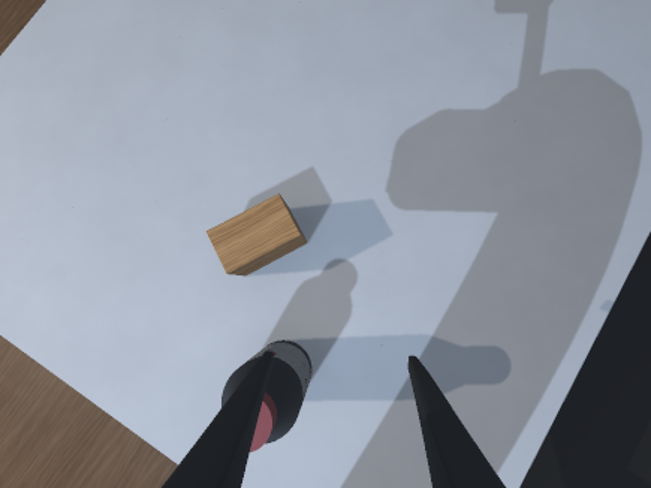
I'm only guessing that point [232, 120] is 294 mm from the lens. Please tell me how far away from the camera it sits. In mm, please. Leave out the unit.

342

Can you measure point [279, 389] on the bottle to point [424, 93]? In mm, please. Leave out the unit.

299

